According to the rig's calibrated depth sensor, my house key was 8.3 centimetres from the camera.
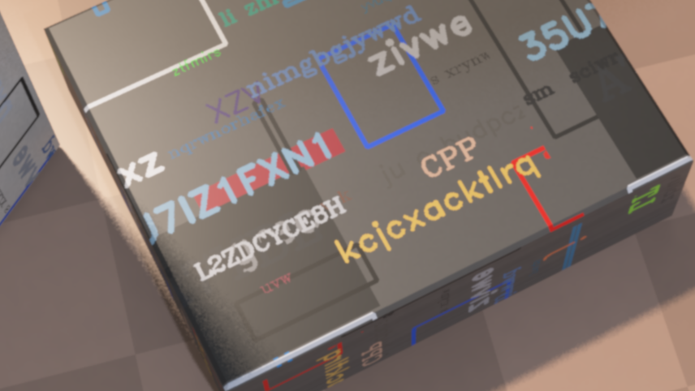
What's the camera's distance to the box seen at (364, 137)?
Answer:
28 centimetres.
